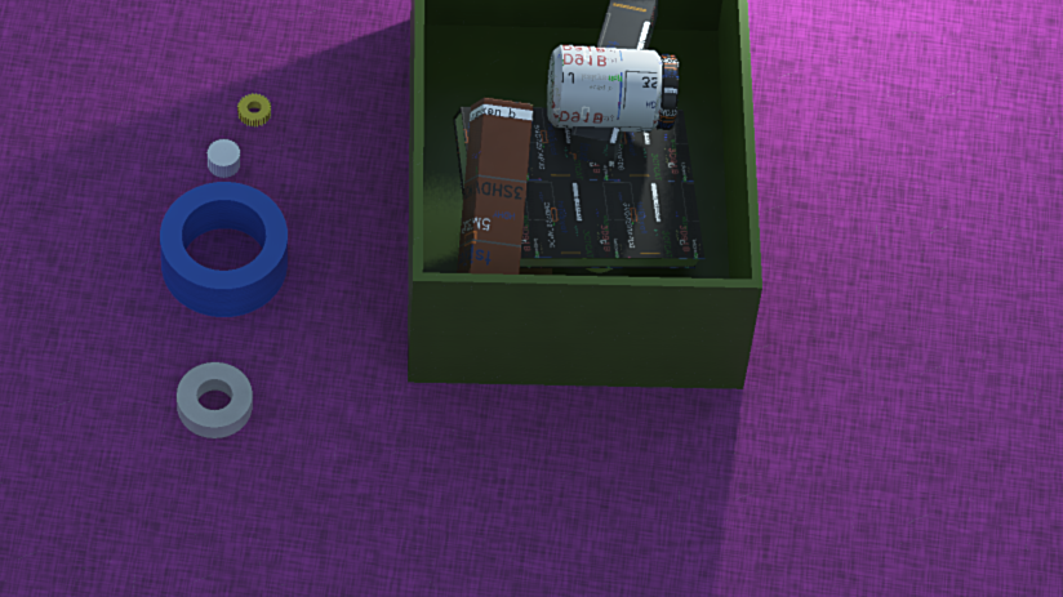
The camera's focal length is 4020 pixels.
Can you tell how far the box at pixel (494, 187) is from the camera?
3.52 m
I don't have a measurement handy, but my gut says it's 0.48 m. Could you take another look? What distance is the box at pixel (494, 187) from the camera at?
3.52 m
